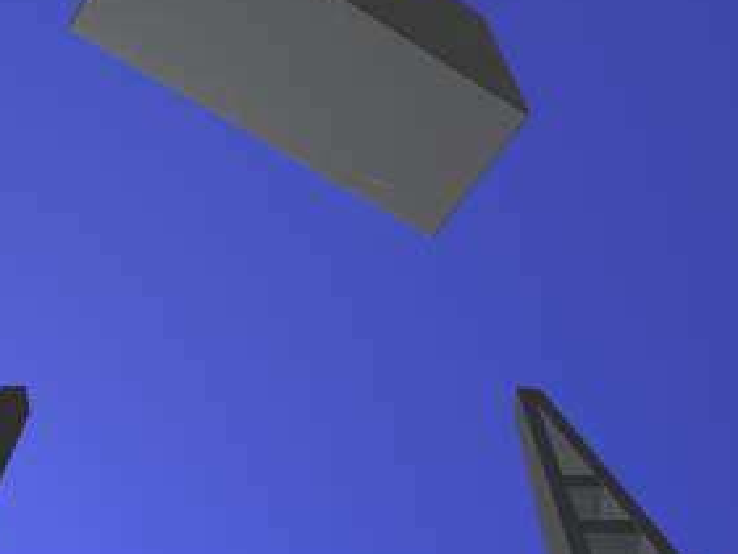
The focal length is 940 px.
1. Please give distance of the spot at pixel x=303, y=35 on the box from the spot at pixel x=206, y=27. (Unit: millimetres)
24 millimeters.
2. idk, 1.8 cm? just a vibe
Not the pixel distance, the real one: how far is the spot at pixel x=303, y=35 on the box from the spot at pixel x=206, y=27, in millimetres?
24 millimeters.
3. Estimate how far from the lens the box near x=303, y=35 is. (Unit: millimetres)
230 millimeters.
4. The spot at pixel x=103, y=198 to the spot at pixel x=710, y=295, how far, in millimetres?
242 millimeters.
